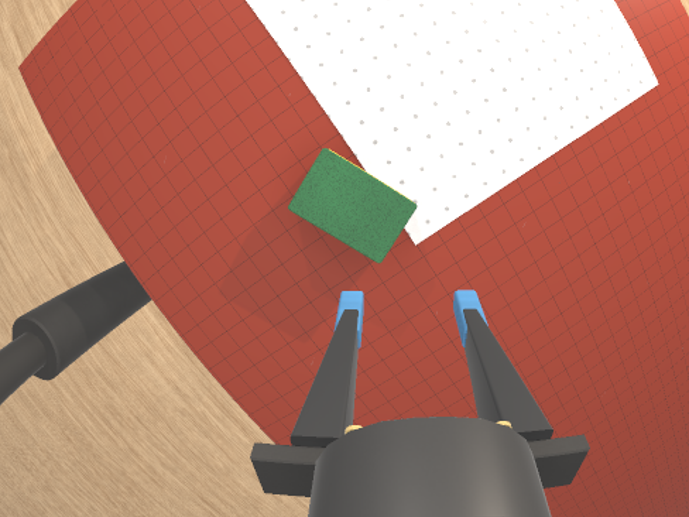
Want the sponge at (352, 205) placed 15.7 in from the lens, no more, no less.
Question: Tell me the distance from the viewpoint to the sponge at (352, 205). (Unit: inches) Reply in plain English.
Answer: The sponge at (352, 205) has a depth from the camera of 13.6 in.

